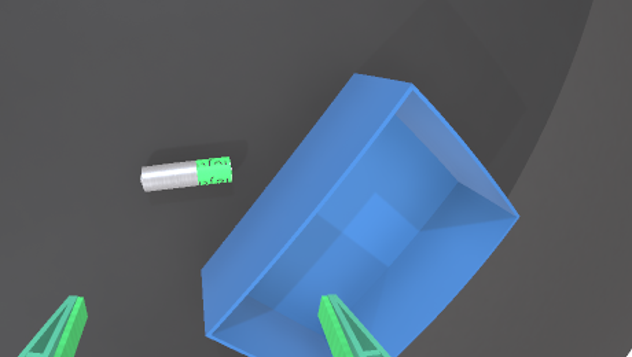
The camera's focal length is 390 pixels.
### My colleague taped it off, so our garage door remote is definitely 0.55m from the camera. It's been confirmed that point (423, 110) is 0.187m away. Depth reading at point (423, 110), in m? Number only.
0.187

